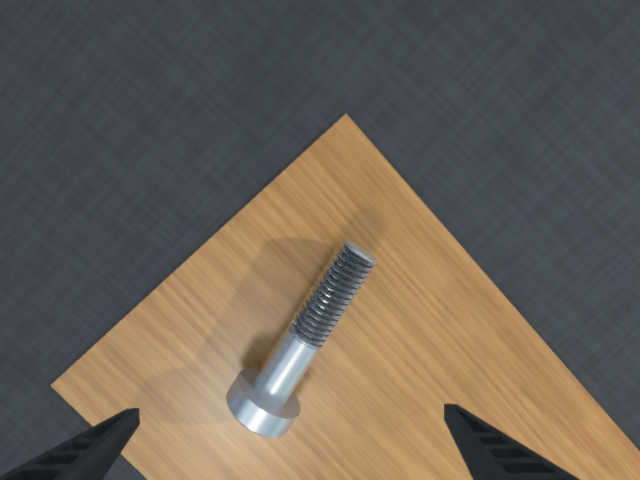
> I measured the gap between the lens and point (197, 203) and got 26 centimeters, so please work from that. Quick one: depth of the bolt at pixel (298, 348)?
Depth: 24 centimeters.
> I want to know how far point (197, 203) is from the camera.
It's 26 centimeters away.
